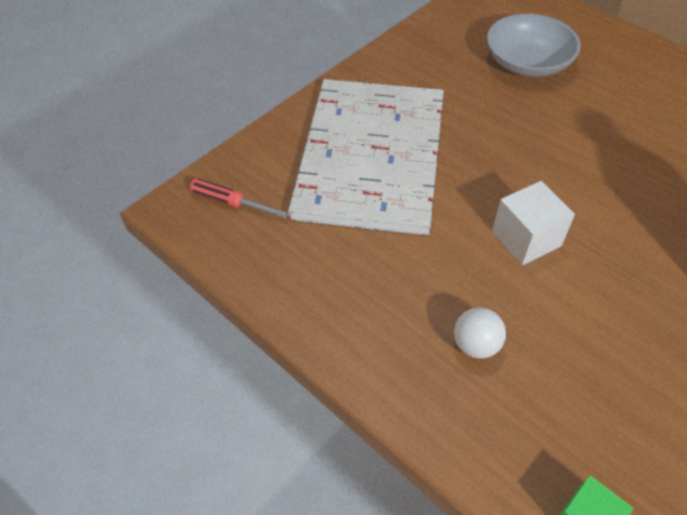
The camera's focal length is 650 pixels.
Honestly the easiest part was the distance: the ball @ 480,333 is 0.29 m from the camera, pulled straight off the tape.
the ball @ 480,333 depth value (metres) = 0.29
